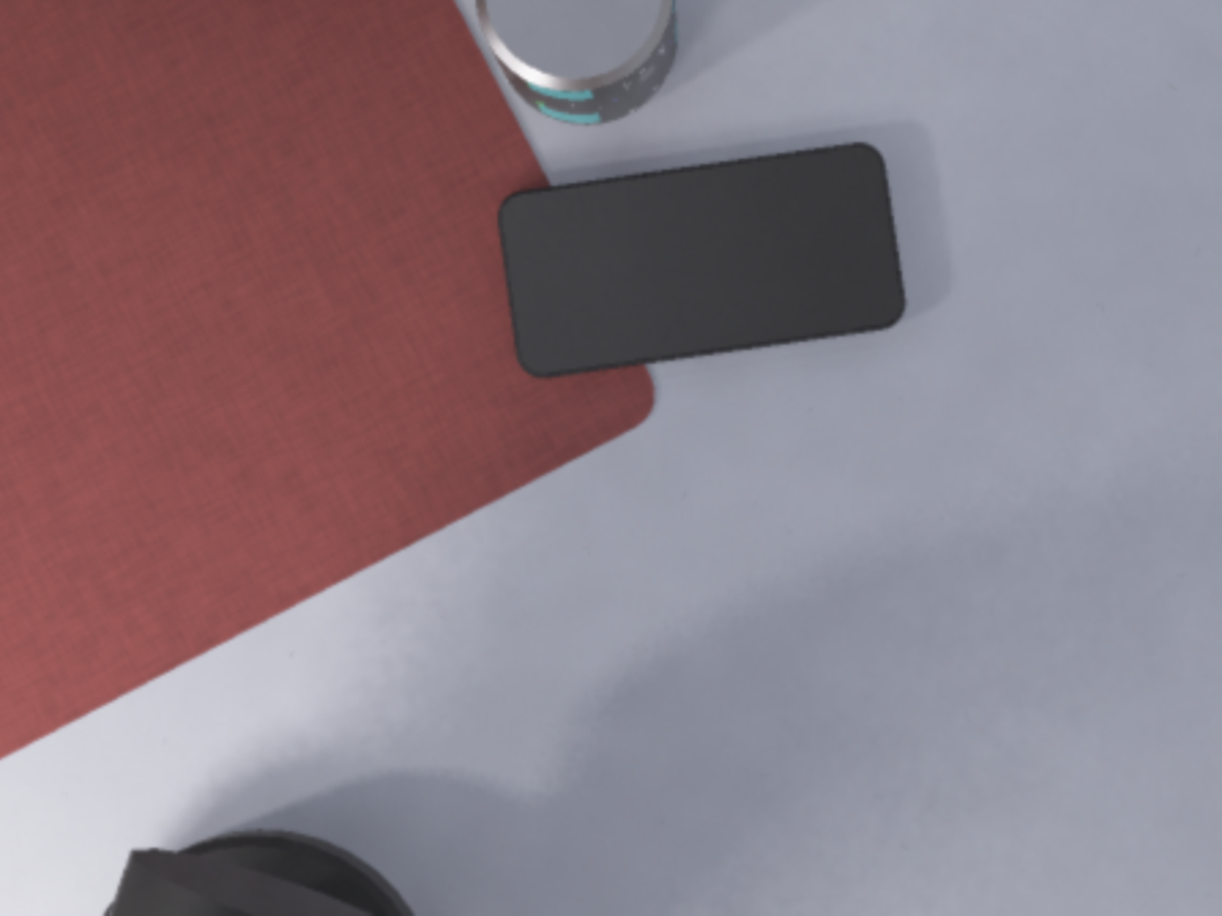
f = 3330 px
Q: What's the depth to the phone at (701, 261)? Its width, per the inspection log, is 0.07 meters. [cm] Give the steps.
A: Real size = 7.0 cm (given)
Endpoints: (688, 169), (714, 353)
Size in the image = √((714 − 688)² + (353 − 169)²) = 186 px
Distance = focal length × real size / size in the image = 3330 × 7.0 / 186 = 125.3 cm
